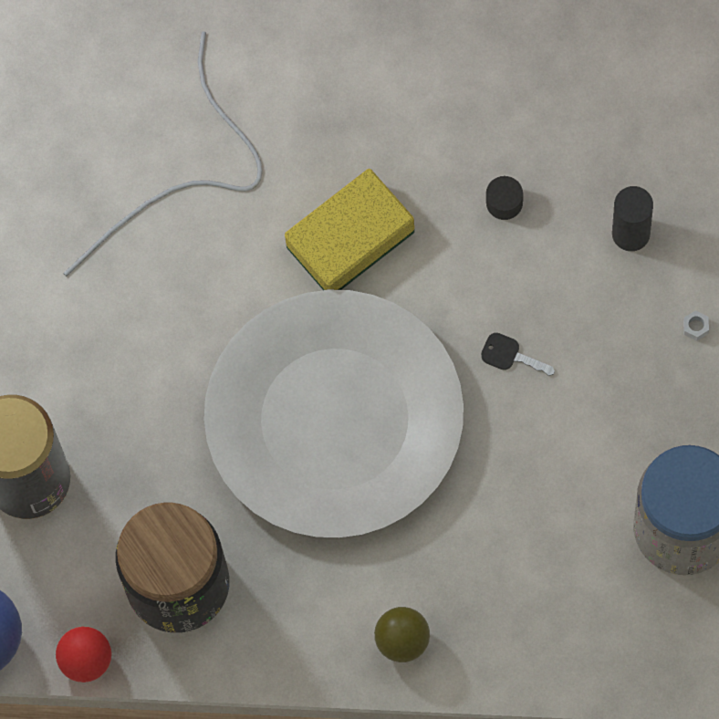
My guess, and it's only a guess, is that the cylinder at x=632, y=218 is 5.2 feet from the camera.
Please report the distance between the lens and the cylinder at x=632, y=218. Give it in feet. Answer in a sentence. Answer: The depth of the cylinder at x=632, y=218 is 9.5 feet.
